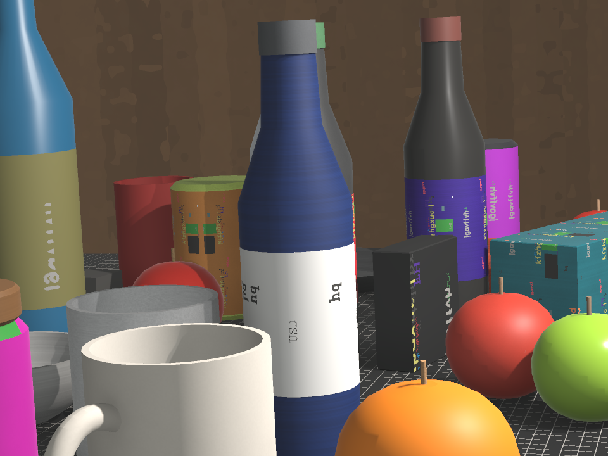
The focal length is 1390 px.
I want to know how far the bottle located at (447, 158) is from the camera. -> 1003 millimetres
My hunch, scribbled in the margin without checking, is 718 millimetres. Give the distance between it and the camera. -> 1003 millimetres
